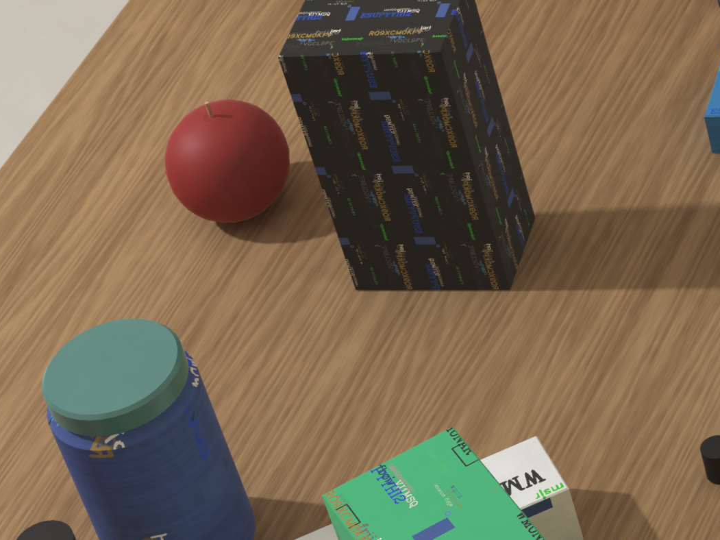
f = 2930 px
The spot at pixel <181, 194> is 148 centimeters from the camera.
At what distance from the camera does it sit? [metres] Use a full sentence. Relative to the camera, the spot at pixel <181, 194> sits at a depth of 1.48 m.
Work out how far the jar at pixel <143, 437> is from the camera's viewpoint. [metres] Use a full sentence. The jar at pixel <143, 437> has a depth from the camera of 1.24 m.
